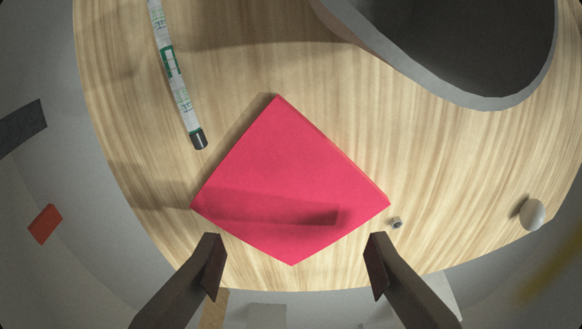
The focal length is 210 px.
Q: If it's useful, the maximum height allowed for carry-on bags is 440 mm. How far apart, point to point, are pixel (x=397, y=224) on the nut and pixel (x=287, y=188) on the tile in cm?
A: 9.8 centimeters
